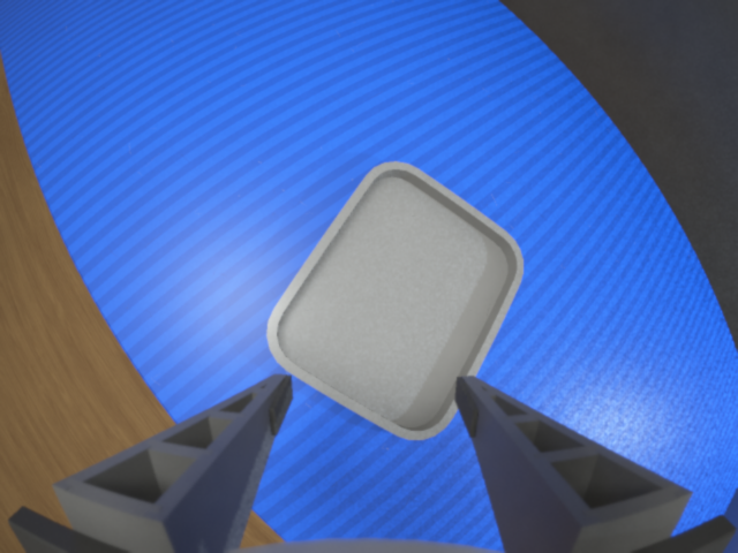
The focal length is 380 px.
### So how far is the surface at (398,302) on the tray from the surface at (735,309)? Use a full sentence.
The vector from the surface at (398,302) on the tray to the surface at (735,309) has a length of 680 mm.

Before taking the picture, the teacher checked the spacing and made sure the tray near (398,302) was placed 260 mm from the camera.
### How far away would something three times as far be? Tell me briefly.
That comes to 780 mm.

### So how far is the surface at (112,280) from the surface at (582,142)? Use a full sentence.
The Euclidean distance from the surface at (112,280) to the surface at (582,142) measures 441 mm.

